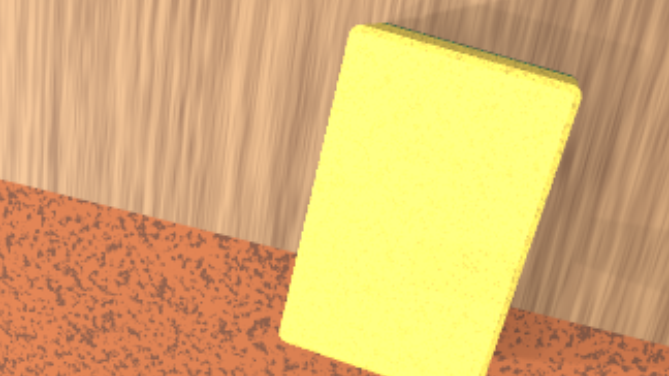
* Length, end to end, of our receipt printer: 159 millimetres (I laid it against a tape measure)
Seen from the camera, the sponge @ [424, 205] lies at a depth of 228 millimetres.
